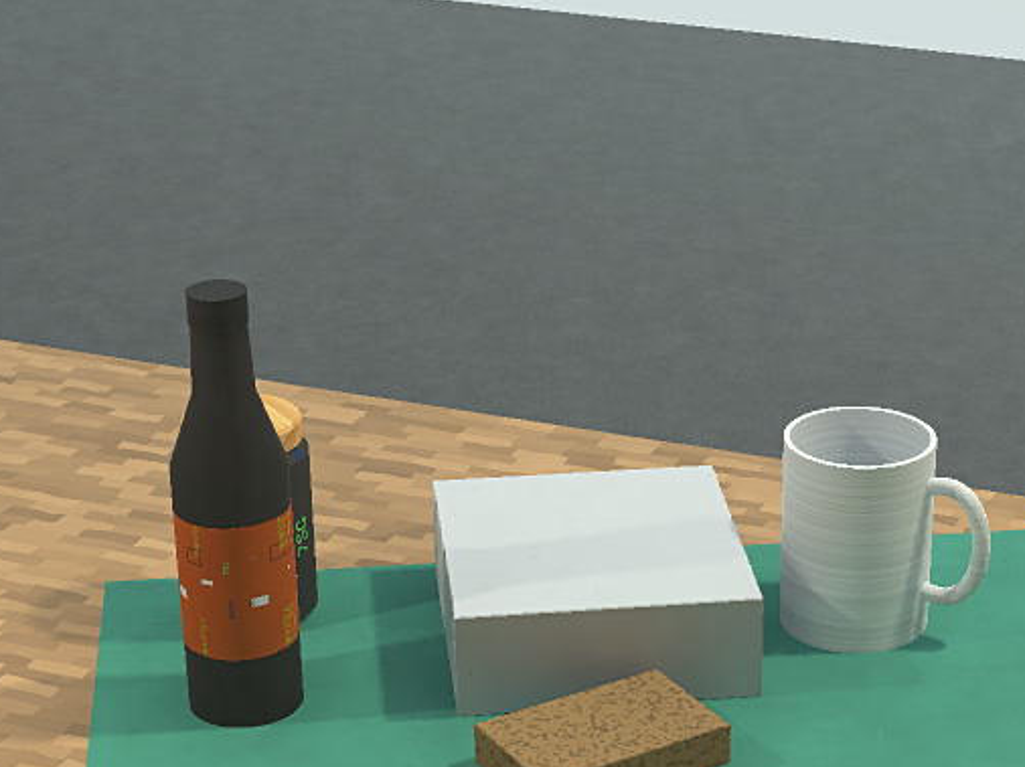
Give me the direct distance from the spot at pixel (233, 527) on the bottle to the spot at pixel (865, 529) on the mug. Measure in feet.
~1.1 ft
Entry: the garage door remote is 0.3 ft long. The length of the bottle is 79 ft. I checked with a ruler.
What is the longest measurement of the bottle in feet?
79 ft can't be right. It looks like about 0.8 ft.
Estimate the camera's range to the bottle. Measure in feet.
I'd estimate 4.5 ft.
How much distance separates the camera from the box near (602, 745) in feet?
Approximately 4.5 ft.
